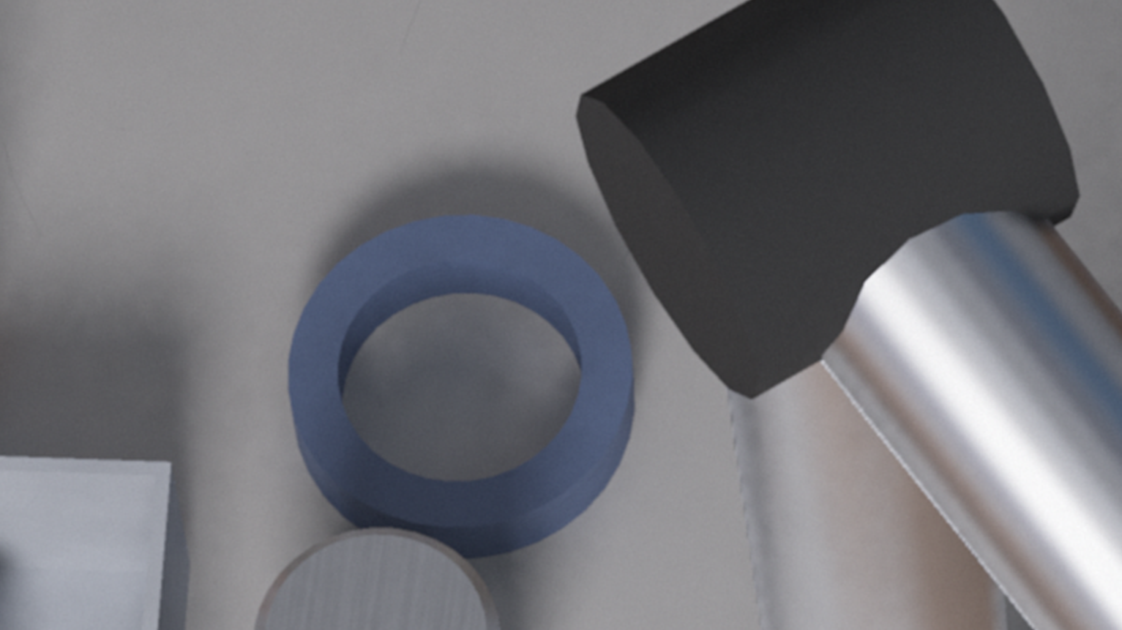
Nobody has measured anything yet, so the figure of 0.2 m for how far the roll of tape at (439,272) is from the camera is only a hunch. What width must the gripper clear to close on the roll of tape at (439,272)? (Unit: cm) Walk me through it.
Distance from the camera ≈ 308.1 cm
Edge pixels: (292, 415), (631, 358)
Apparent size = √((631 - 292)² + (415 - 358)²) = 344 px
Focal length ≈ 9950 px
True size = distance from the camera · apparent size / focal length = 308.1 · 344 / 9950 = 10.7 cm
